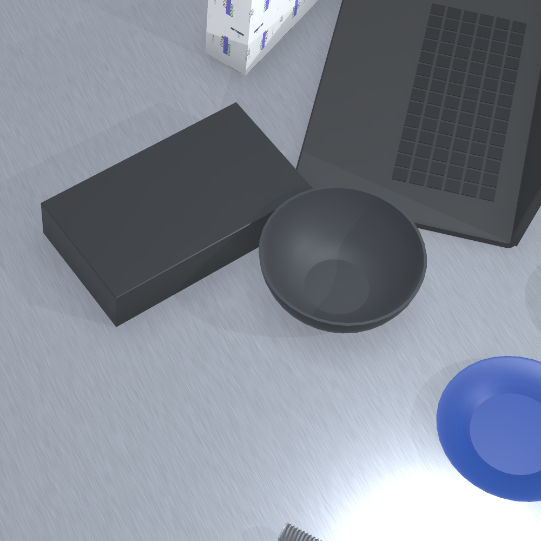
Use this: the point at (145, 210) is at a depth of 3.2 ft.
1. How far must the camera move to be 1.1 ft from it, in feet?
2.1 ft
